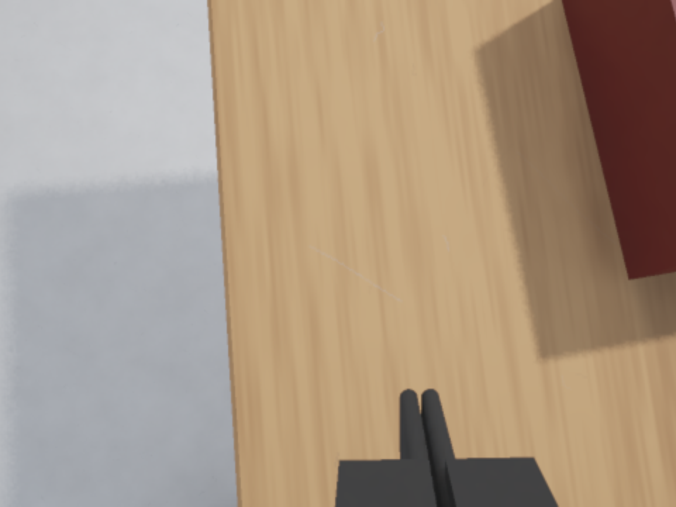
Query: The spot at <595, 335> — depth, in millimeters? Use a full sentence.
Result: In camera coordinates, the spot at <595, 335> has a depth of 227 mm.
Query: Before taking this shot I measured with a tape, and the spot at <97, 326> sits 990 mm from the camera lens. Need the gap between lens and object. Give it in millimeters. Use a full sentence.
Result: Relative to the camera, the spot at <97, 326> sits at a depth of 990 mm.
